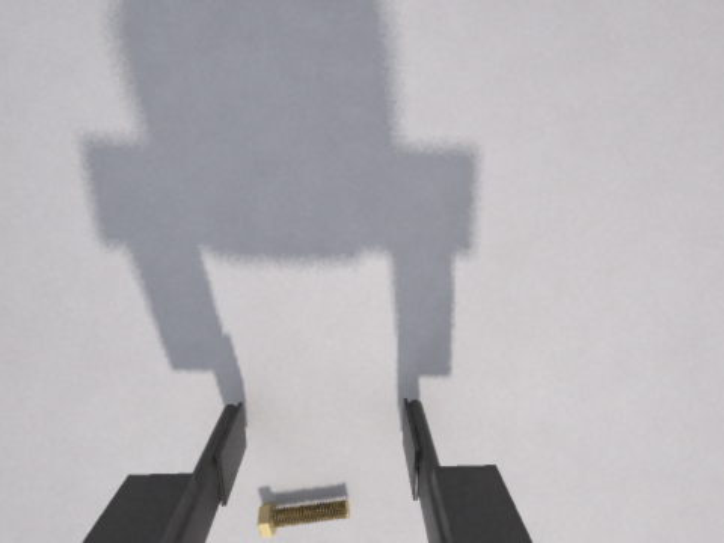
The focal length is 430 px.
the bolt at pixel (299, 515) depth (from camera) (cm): 14.1
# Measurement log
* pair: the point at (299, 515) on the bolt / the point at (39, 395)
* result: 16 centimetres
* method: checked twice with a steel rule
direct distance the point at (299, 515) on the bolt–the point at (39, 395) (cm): 16
